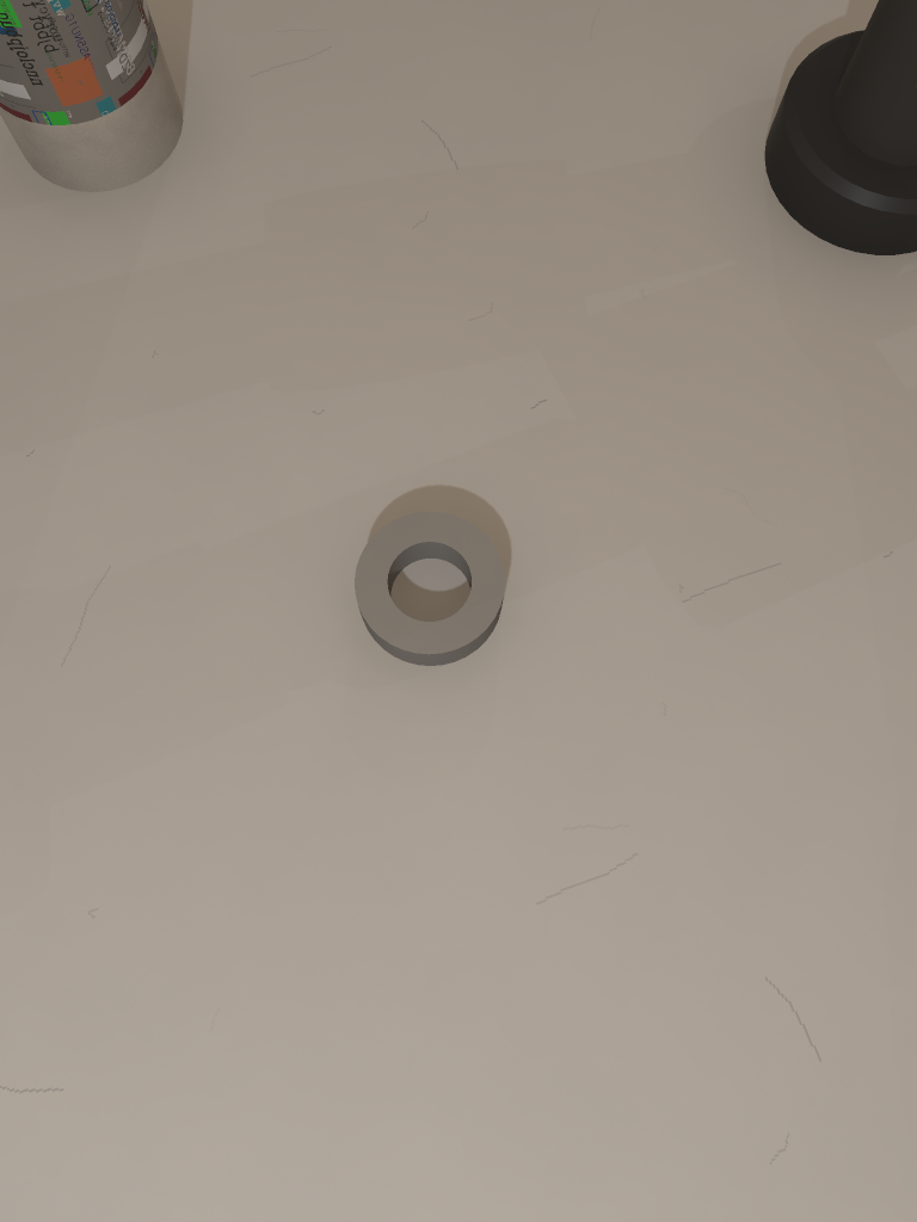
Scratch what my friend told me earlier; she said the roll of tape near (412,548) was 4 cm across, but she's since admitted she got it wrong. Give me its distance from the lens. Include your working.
Actual size ≈ 5.6 cm
Edges: (355, 588), (503, 588)
Apparent size = 503 − 355 = 148 px
Focal length ≈ 980 px
Depth = focal length × actual size / apparent size = 980 × 5.6 / 148 = 37.1 cm
